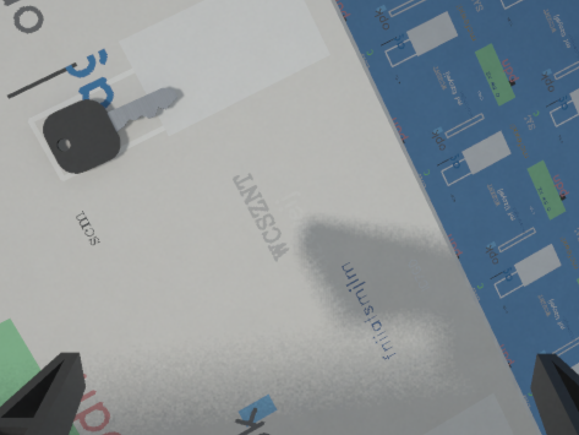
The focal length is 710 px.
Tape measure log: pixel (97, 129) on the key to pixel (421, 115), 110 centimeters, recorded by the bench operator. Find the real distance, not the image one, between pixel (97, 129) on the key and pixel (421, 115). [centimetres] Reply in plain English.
110 centimeters
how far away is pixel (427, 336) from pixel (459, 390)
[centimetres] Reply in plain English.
2.8 centimeters
